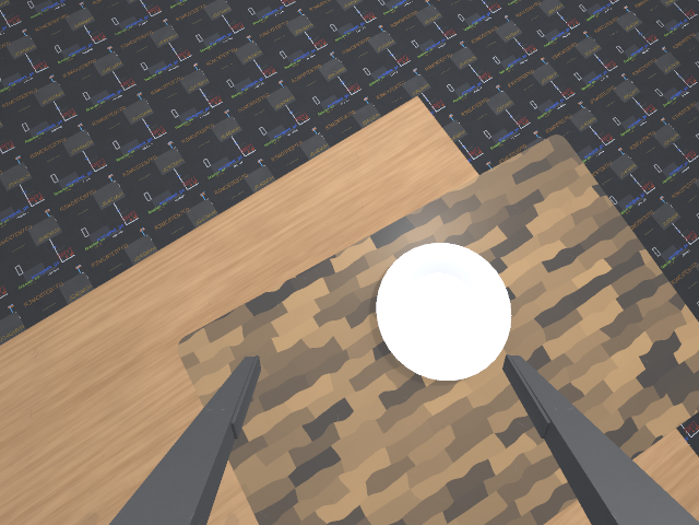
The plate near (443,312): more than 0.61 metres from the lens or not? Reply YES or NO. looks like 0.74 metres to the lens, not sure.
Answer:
NO.
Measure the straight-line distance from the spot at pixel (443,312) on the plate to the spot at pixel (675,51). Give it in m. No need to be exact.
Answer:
1.86 metres.
